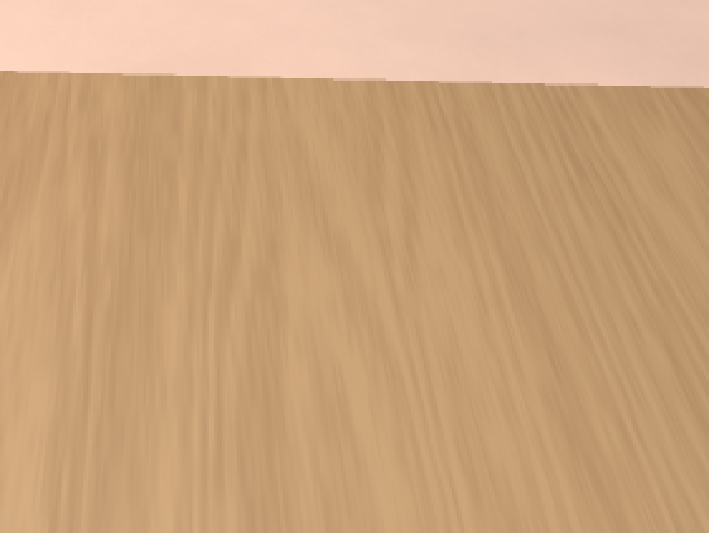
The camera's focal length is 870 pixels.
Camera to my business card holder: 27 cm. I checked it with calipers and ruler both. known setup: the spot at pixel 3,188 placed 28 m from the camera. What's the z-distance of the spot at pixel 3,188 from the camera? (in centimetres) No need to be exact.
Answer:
28 m can't be right. It looks like about 28 cm.
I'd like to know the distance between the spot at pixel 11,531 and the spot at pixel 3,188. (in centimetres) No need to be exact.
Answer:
12 cm
